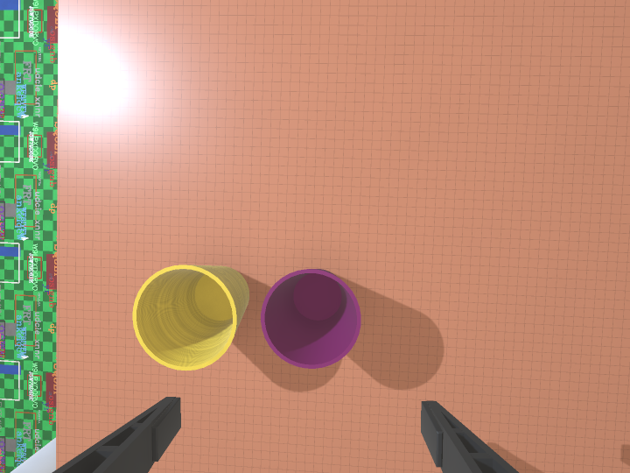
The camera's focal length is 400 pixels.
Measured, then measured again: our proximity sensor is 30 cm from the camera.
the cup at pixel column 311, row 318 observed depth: 38.7 cm
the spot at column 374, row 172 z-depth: 38 cm
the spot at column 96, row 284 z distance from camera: 40.3 cm
